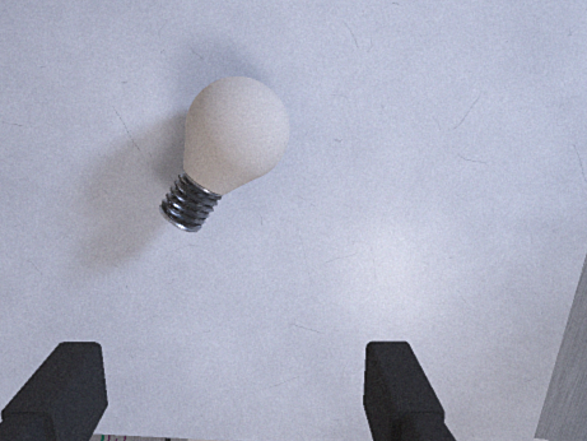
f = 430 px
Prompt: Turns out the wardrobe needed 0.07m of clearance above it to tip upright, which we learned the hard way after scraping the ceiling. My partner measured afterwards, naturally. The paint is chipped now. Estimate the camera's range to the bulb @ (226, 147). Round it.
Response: The depth is 0.19m.

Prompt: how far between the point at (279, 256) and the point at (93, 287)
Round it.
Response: The distance is about 0.12m.

